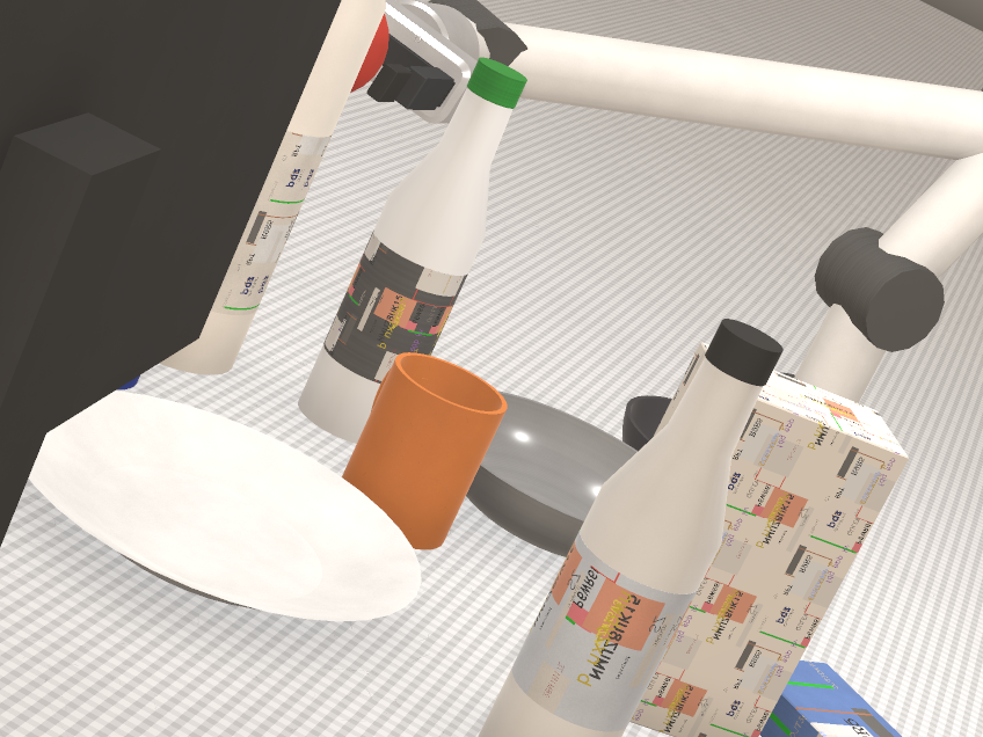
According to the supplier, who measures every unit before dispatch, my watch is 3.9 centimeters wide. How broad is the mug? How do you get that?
Depth ≈ 125.4 cm
Edges: (366, 424), (474, 475)
Size in pixels = √((474 - 366)² + (475 - 424)²) = 119 px
Focal length ≈ 2340 px
True size = depth × size in pixels / focal length = 125.4 × 119 / 2340 = 6.4 cm
